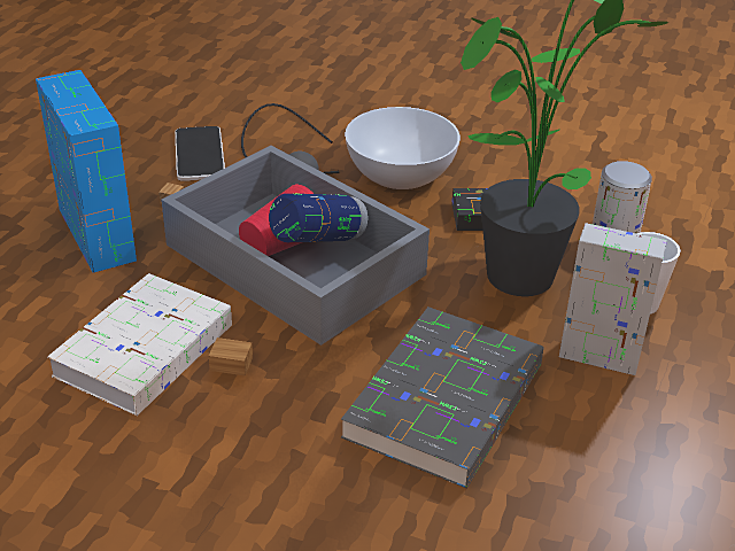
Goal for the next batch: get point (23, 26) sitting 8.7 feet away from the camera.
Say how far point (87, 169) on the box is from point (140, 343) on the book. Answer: Roughly 0.8 feet.
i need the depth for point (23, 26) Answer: It's about 6.6 feet away.
